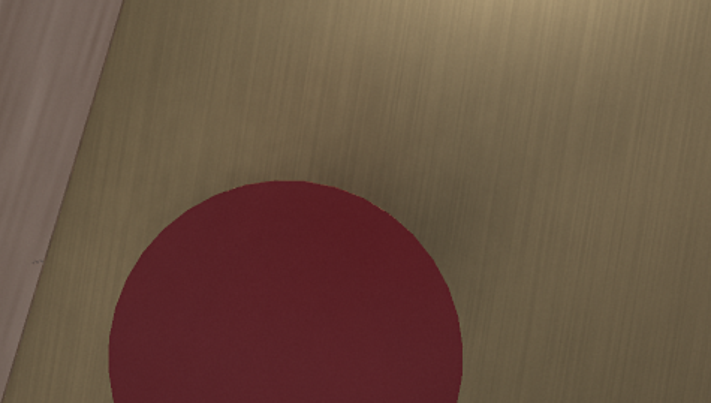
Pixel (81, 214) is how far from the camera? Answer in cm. Pixel (81, 214) sits about 24 cm away.
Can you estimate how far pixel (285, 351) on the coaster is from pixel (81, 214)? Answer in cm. That's roughly 7 cm.
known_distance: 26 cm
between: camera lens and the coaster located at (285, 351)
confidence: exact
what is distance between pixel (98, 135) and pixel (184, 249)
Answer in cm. 4 cm
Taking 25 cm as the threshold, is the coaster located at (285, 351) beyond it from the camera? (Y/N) Y
